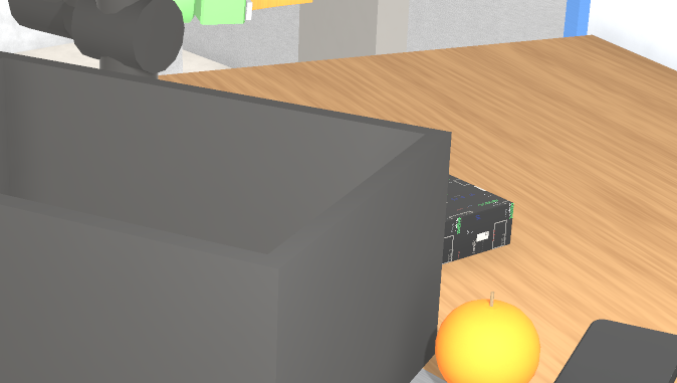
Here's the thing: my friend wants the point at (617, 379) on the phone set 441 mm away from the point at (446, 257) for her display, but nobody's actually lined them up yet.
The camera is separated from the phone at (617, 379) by 974 mm.
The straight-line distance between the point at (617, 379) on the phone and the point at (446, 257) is 230 mm.
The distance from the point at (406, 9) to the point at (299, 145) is 2683 mm.
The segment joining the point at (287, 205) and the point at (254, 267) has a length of 276 mm.
